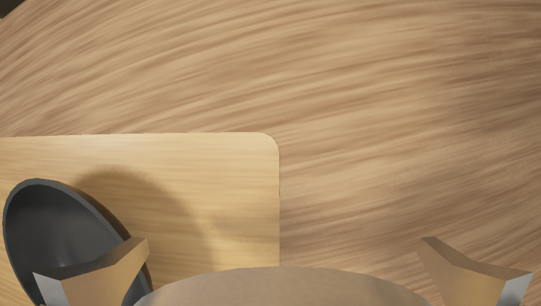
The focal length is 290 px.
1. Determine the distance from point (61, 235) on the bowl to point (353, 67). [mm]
185
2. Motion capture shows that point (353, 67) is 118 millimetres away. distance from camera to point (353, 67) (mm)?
118
